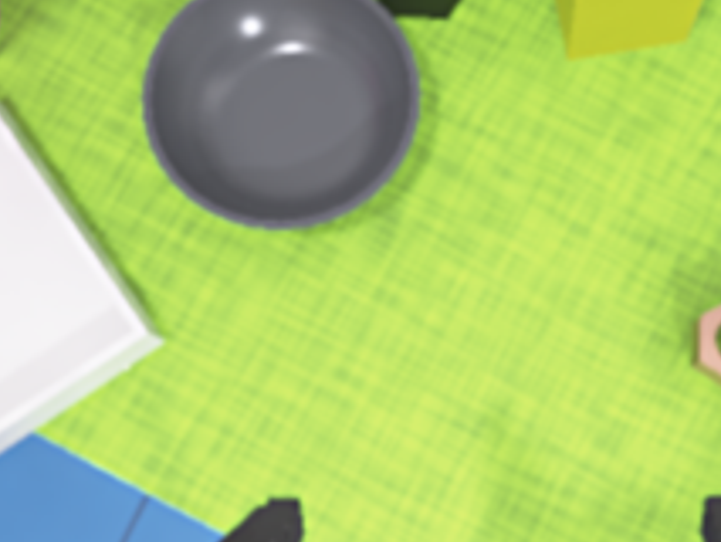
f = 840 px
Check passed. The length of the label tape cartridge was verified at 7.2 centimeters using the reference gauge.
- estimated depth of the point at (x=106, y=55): 33 centimeters
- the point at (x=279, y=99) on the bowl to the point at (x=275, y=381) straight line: 10 centimeters
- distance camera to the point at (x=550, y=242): 29 centimeters
